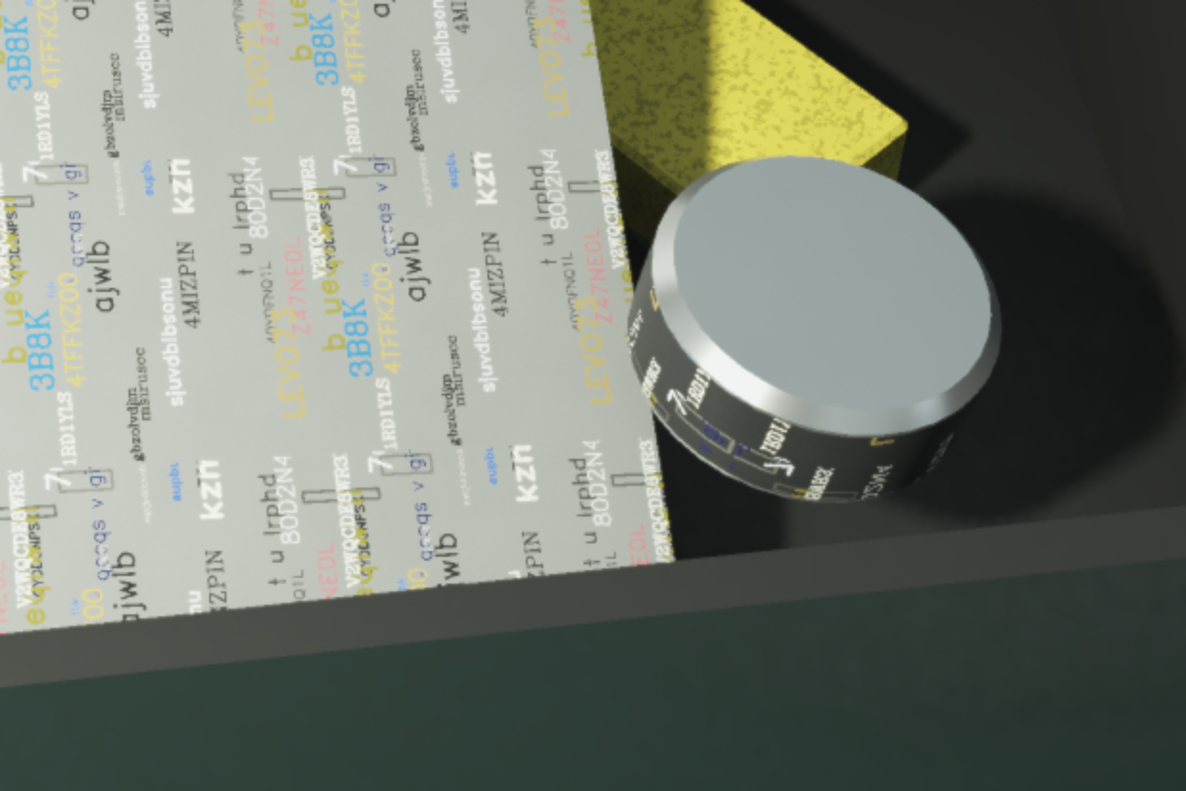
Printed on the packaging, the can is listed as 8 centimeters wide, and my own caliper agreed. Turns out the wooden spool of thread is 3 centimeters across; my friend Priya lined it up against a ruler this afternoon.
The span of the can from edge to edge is 8 centimeters.
